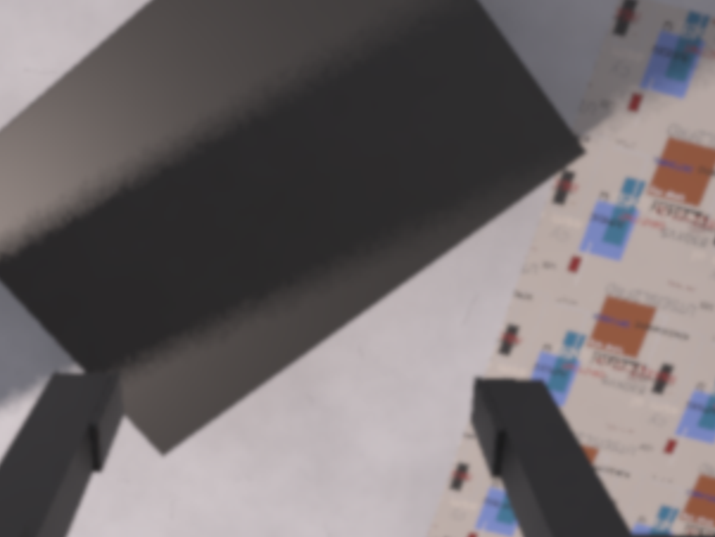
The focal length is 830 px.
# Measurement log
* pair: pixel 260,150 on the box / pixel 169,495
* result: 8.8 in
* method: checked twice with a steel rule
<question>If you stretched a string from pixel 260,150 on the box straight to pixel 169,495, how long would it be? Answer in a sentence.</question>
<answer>A straight line from pixel 260,150 on the box to pixel 169,495 would be 8.8 in long.</answer>
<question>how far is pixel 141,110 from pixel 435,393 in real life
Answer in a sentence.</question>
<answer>The direct distance between pixel 435,393 and pixel 141,110 works out to 8.8 in.</answer>
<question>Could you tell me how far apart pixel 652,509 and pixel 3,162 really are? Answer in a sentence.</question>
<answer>A string stretched from pixel 652,509 to pixel 3,162 would measure 15.9 in.</answer>
